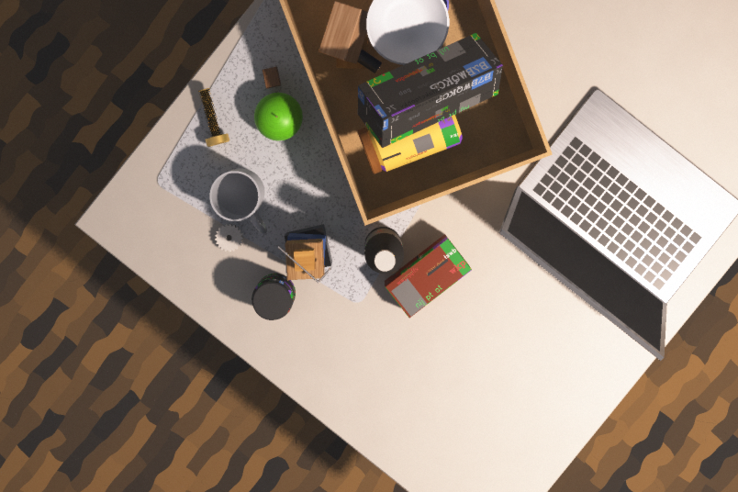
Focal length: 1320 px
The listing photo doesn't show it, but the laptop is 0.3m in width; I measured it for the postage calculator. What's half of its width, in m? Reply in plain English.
Going by the figure you gave, it's 0.15m.
